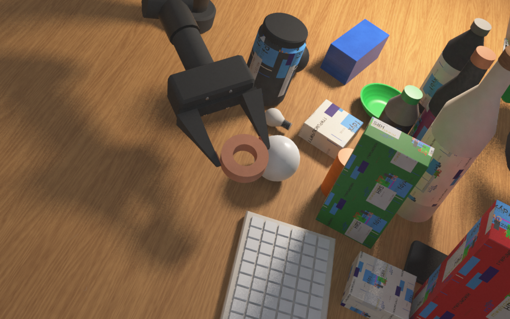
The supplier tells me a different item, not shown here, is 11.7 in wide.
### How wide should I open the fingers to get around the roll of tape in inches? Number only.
2.4

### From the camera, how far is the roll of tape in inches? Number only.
34.8

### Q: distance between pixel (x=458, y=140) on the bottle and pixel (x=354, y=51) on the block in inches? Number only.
13

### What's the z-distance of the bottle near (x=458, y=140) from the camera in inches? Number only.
34.6

